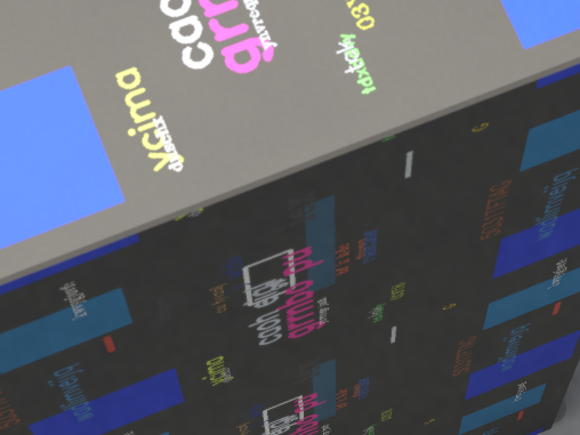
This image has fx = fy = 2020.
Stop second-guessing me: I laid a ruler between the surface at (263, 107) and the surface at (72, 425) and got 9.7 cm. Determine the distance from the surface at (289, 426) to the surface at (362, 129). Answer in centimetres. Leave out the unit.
15
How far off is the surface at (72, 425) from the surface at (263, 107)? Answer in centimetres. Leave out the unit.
9.7
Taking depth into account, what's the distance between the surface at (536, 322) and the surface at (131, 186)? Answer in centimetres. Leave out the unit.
16.5
